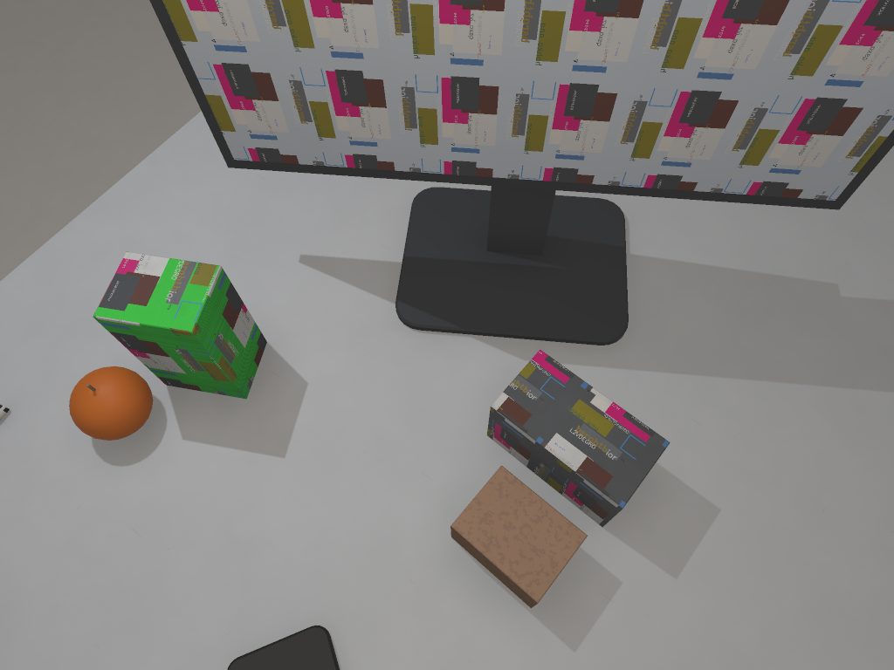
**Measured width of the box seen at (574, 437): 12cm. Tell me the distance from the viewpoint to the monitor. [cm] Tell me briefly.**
Depth: 45.7cm.

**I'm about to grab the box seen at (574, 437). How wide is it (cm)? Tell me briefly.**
12cm

